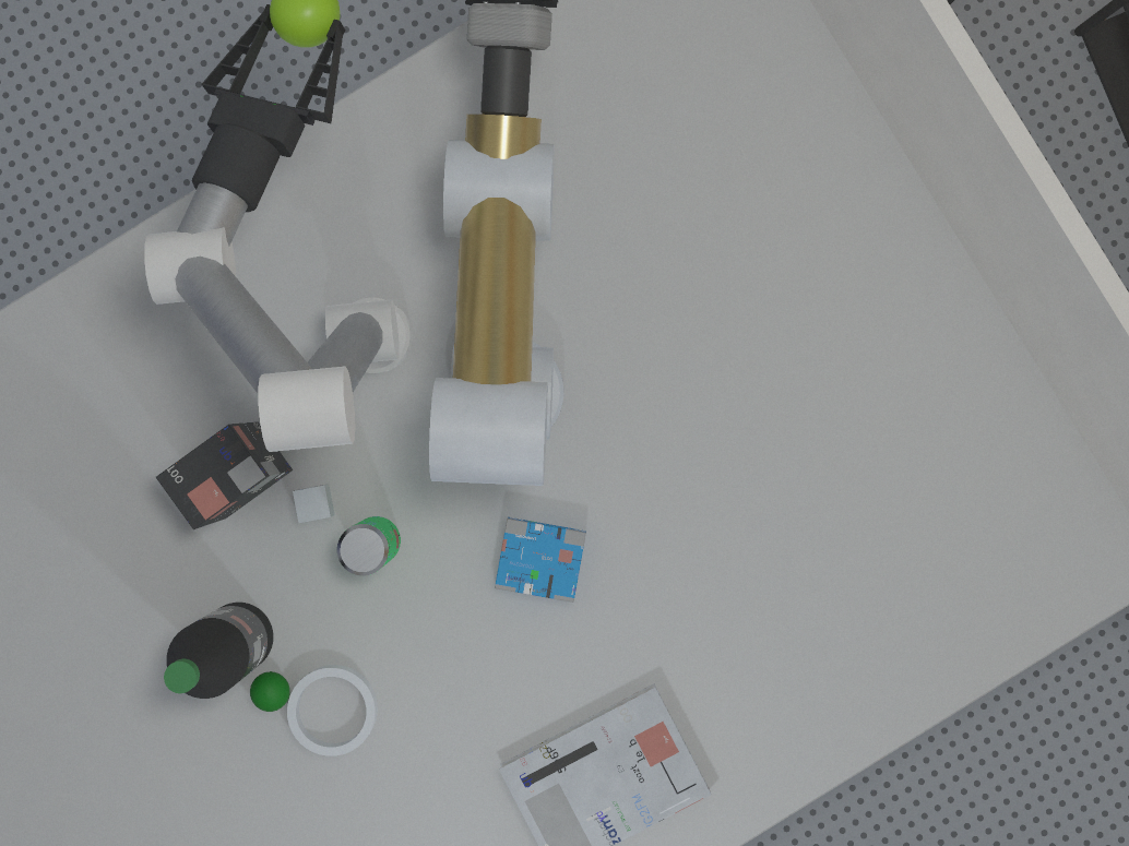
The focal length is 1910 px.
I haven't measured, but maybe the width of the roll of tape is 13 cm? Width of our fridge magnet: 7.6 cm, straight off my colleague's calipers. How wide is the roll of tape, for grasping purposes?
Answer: 10 cm
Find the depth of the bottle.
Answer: 186 cm
